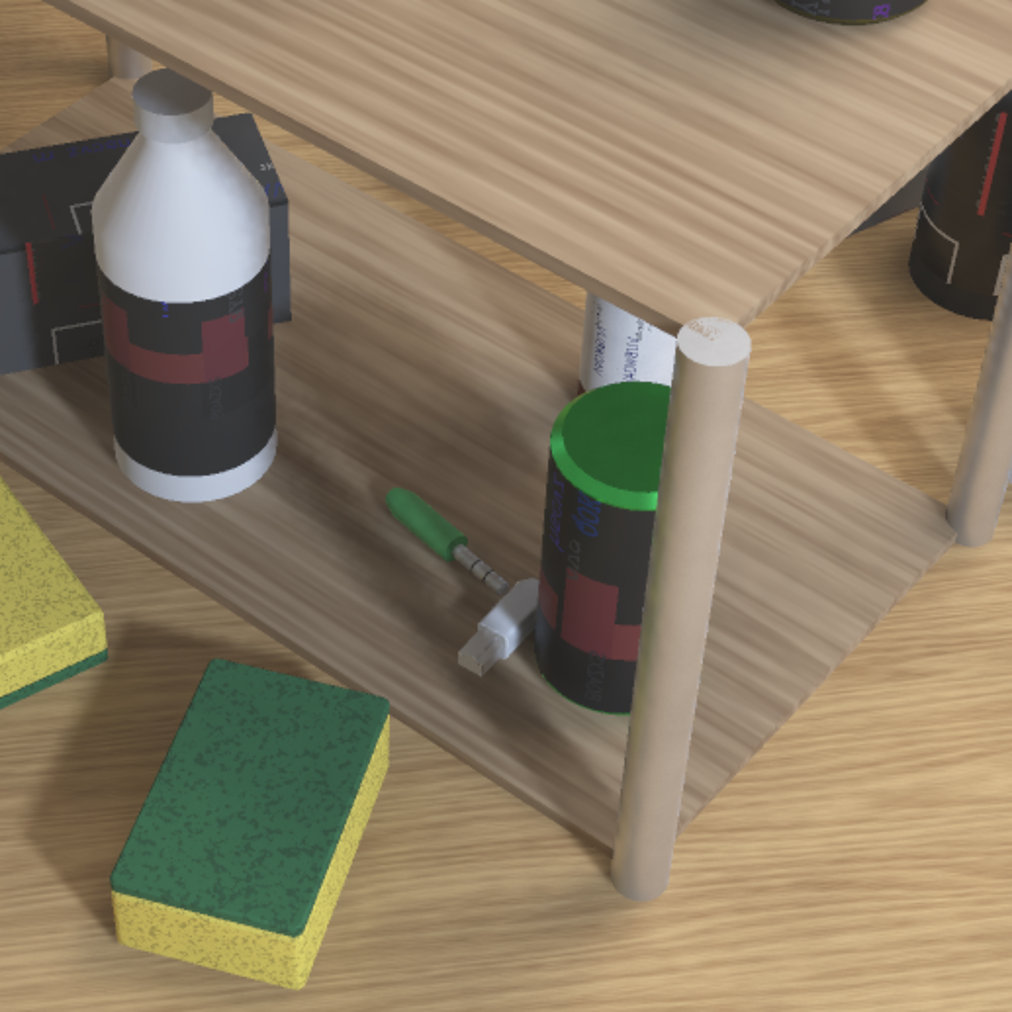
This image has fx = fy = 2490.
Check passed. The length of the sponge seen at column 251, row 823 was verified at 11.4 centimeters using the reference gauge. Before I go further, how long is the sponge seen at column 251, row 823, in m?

0.114 meters.

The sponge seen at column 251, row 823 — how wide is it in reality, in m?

0.077 meters

